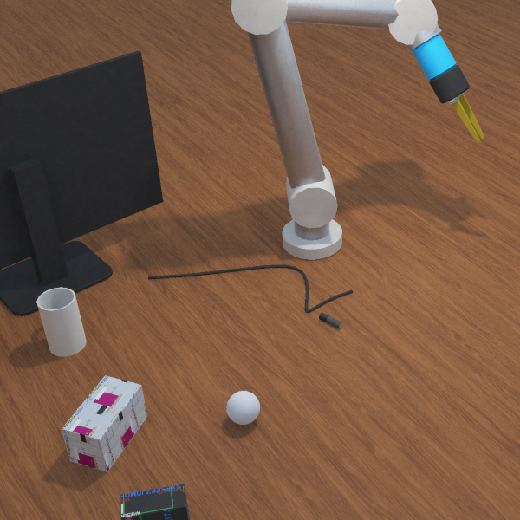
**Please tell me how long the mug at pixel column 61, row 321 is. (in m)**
~0.13m

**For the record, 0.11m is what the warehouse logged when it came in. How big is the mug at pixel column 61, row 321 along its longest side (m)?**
0.11m

